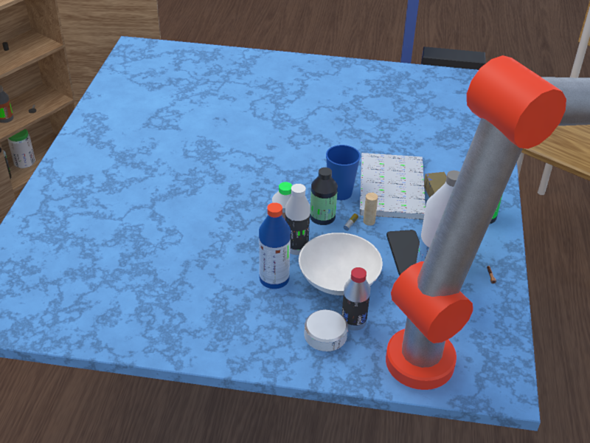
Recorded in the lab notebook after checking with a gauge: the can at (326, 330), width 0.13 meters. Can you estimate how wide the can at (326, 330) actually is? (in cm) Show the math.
Real span = 13.0 cm, as given
Answer: 13.0 cm
